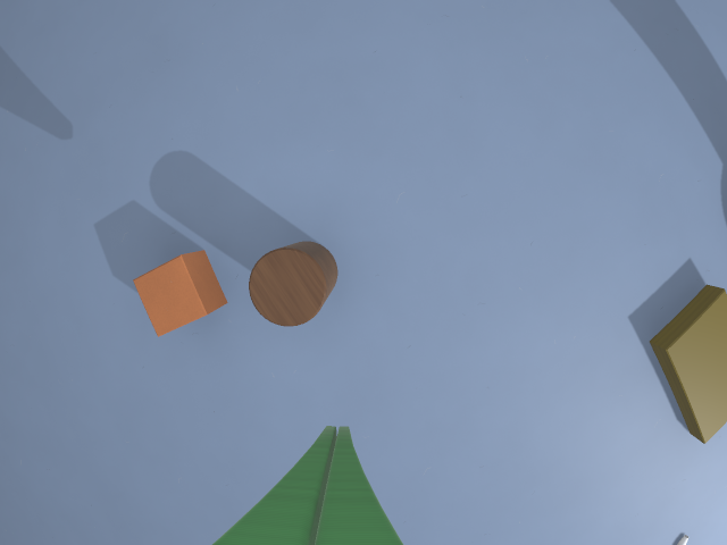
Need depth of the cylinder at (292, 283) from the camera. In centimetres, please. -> about 17.7 cm
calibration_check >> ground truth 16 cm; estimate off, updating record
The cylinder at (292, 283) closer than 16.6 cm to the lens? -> yes
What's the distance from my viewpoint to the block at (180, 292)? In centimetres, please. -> about 18.1 cm
